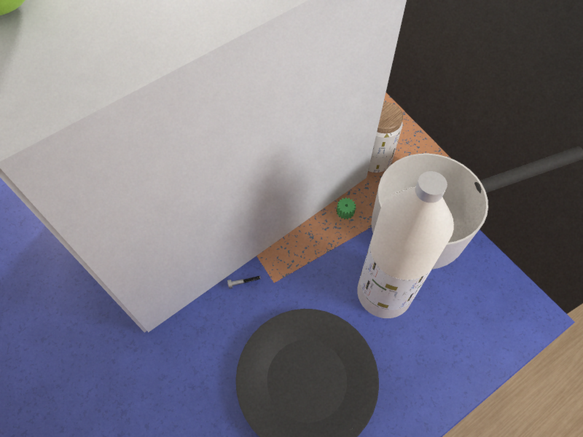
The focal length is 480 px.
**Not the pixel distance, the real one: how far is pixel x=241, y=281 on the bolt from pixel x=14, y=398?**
366 mm

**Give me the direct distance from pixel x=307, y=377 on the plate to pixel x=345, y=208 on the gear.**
288 mm

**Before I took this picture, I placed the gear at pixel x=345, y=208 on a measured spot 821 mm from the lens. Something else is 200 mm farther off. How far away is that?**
1021 mm

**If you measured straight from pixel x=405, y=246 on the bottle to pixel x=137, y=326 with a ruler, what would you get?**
442 mm

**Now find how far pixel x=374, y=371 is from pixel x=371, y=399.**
39 mm

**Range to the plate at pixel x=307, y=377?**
698 mm

